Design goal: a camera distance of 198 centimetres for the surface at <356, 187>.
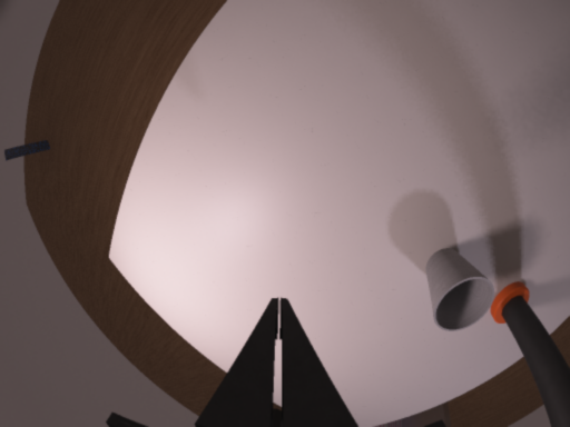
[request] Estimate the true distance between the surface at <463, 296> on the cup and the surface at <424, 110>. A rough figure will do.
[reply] 27 centimetres
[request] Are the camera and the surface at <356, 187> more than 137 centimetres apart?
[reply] no
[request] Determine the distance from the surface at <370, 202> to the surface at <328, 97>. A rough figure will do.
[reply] 15 centimetres
